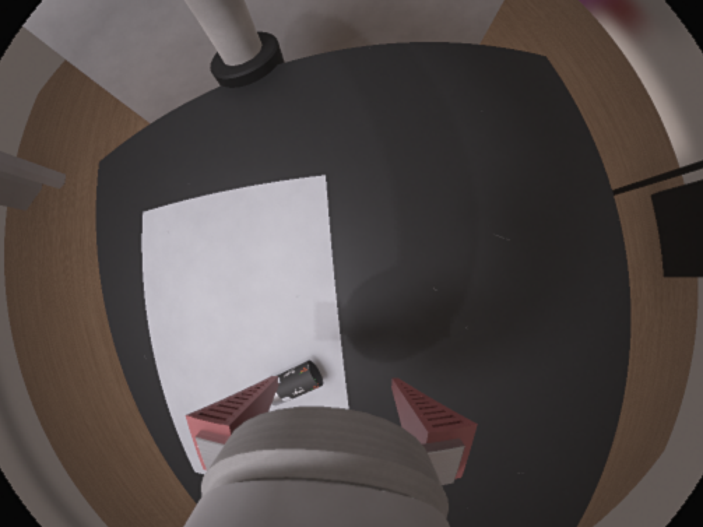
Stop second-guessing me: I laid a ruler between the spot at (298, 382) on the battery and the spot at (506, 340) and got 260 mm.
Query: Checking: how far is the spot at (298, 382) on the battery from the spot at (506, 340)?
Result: 260 mm
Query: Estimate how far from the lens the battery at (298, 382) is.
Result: 242 mm
